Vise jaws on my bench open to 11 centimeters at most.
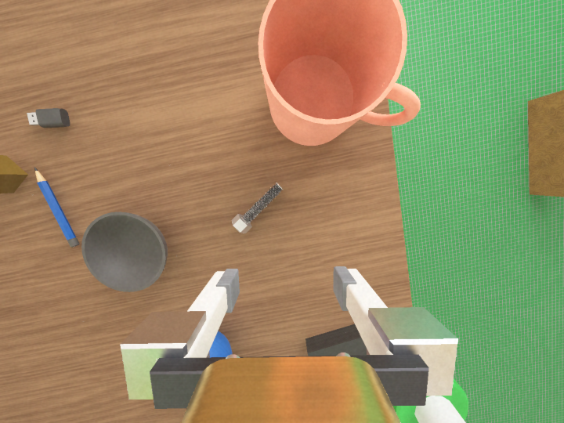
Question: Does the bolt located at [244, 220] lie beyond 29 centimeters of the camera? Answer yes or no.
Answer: No.

